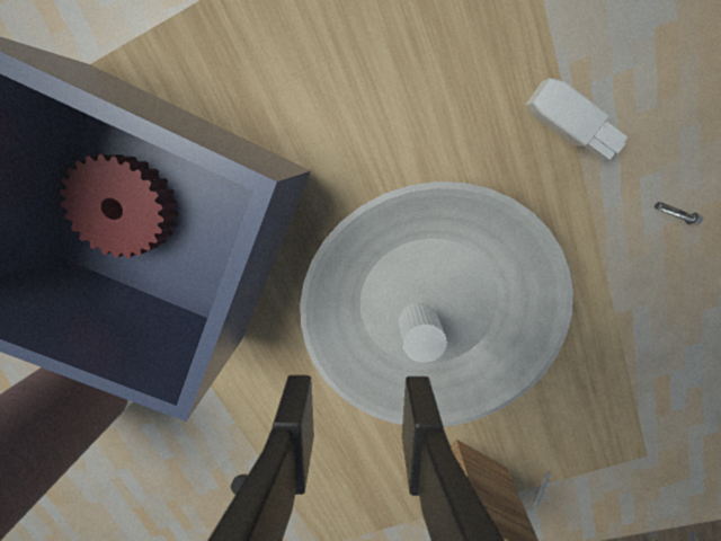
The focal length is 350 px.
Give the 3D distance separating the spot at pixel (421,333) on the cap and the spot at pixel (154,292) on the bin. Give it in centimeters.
15.5 cm

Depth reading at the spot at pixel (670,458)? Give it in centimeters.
23.7 cm

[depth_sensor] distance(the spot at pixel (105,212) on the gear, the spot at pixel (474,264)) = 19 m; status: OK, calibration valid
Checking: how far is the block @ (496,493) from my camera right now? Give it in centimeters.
21.1 cm

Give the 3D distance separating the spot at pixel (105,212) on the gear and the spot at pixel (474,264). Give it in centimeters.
About 19.4 cm, going by the photo. Is 19 m a typo?

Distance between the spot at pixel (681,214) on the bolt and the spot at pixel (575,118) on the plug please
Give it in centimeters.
8.1 cm

